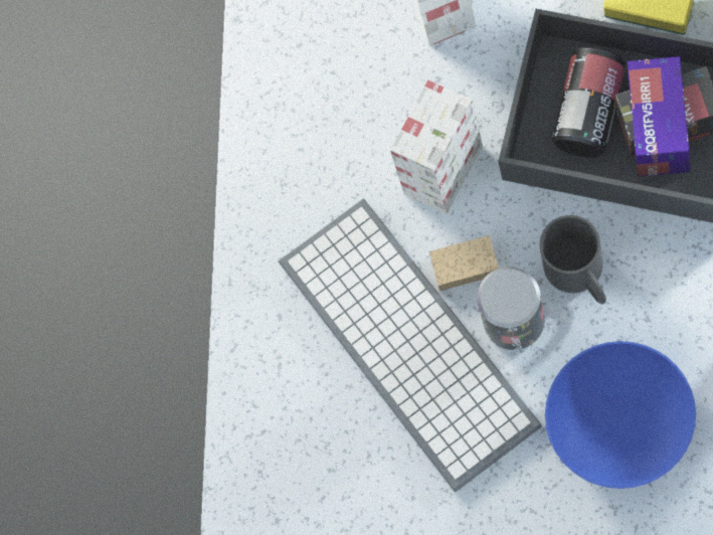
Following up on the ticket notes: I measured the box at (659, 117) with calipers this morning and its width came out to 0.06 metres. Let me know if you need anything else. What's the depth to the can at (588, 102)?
Roughly 3.75 metres.

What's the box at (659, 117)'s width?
0.06 metres.

